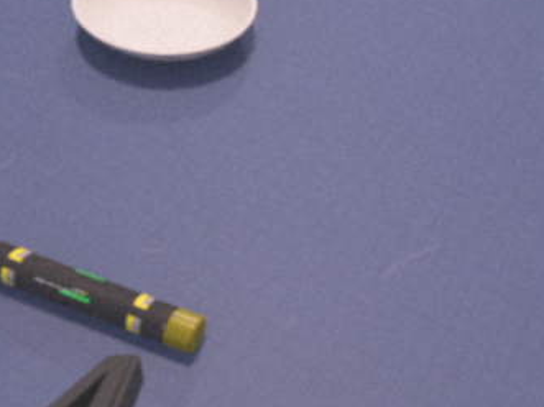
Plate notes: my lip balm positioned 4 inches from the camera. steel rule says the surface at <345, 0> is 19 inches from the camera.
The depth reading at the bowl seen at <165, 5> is 18 inches.
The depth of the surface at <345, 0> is 19 inches.
